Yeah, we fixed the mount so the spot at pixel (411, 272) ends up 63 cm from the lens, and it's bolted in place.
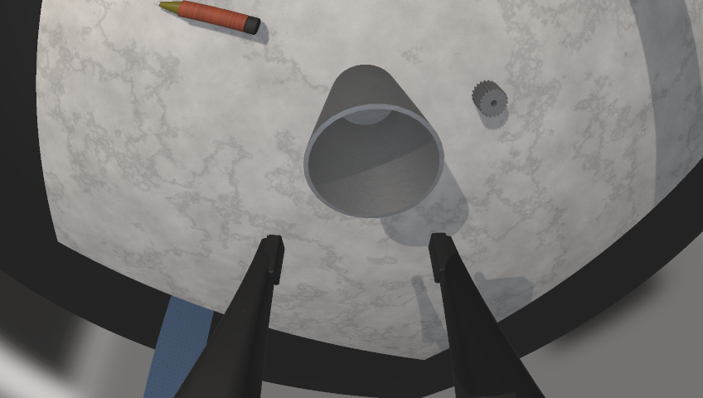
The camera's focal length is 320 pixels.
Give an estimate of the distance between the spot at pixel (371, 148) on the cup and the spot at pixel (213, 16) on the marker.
Straight line: 23.6 cm.

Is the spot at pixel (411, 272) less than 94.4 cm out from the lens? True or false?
true

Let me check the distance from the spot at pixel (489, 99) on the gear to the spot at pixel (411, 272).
39.6 cm

